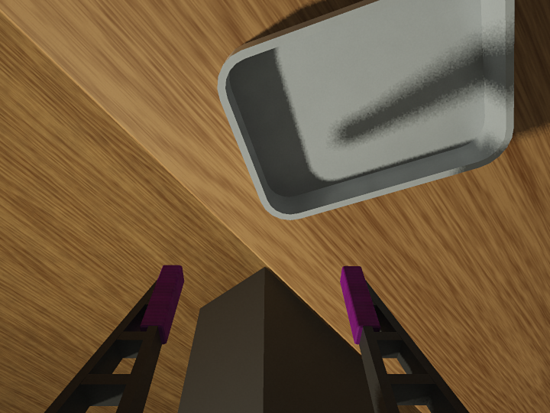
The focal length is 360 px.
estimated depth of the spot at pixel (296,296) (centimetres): 139.8
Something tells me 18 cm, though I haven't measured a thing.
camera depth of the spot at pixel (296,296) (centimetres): 139.8
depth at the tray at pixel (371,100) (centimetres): 17.6
